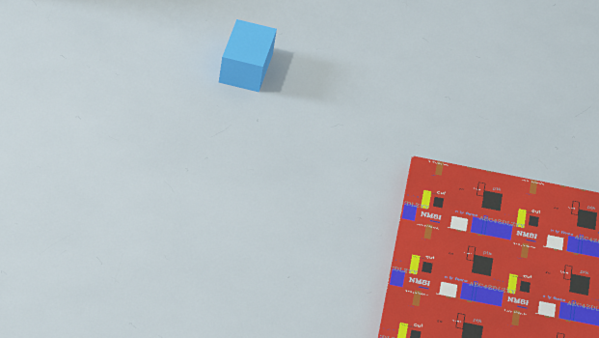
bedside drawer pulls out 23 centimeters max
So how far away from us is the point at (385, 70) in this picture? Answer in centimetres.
183 centimeters
